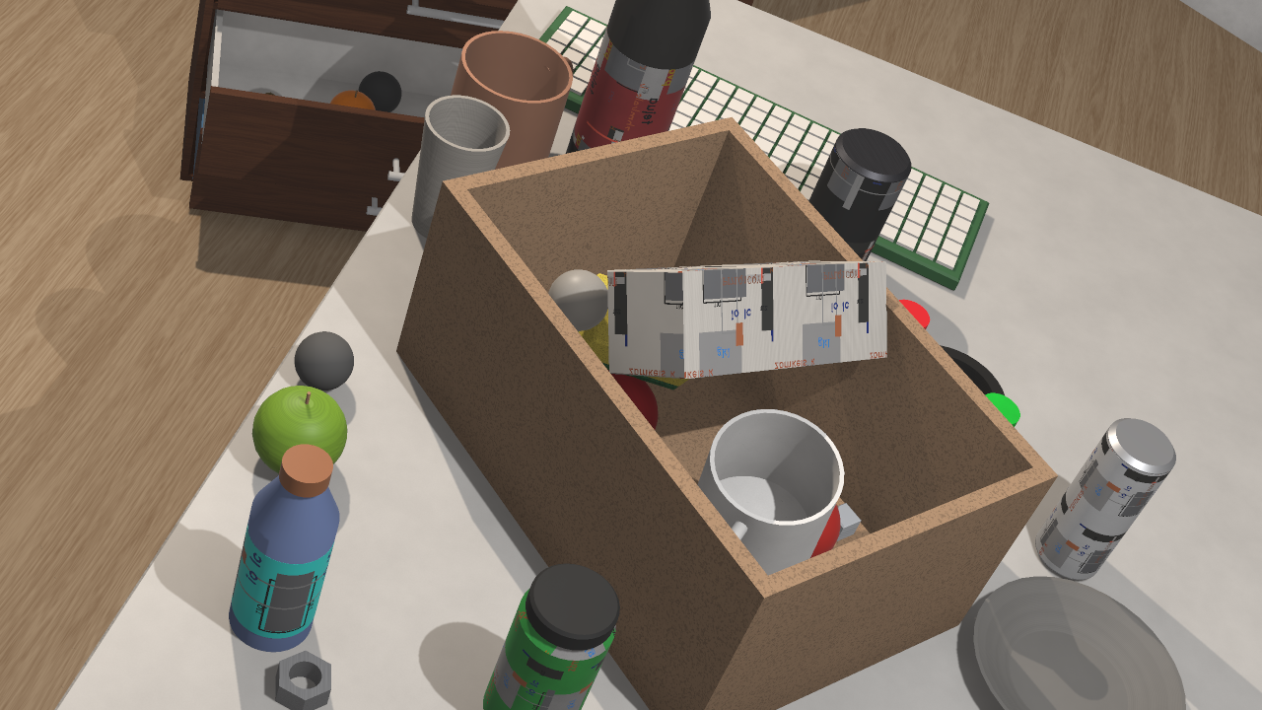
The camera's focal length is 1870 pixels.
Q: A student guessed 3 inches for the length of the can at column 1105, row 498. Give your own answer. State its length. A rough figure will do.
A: Around 5 inches
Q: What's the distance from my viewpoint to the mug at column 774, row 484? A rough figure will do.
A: Around 52 inches
